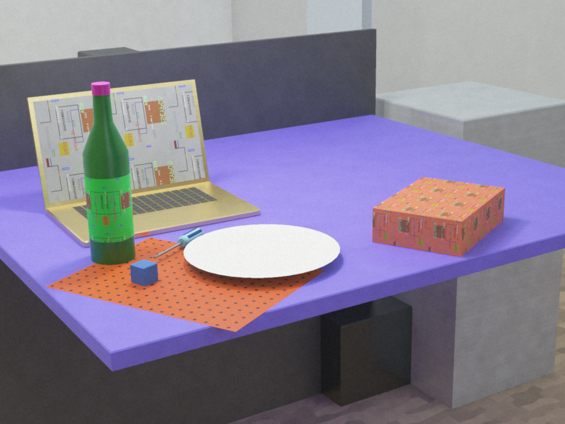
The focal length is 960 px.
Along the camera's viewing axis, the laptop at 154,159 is 200 centimetres out.
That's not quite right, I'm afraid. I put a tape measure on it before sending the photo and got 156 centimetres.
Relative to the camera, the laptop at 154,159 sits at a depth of 156 centimetres.
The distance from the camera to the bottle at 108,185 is 123 centimetres.
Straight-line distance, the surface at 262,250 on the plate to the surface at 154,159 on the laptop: 35 centimetres.
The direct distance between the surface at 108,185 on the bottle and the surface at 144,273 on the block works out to 13 centimetres.
